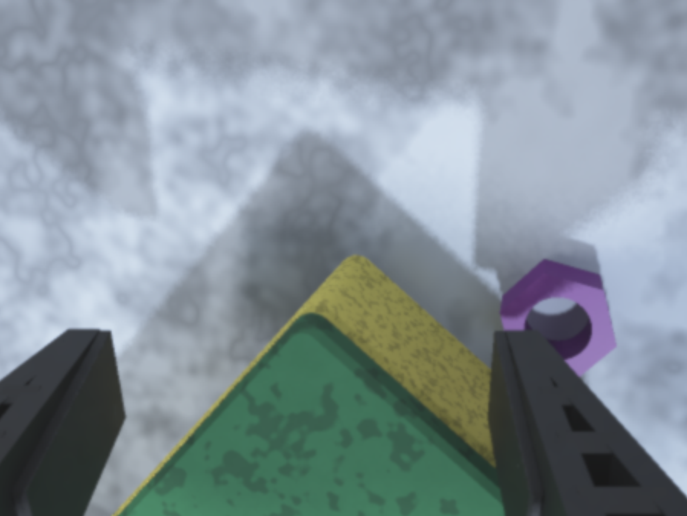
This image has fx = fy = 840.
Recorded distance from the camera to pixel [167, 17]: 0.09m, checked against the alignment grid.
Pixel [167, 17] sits 0.09m from the camera.
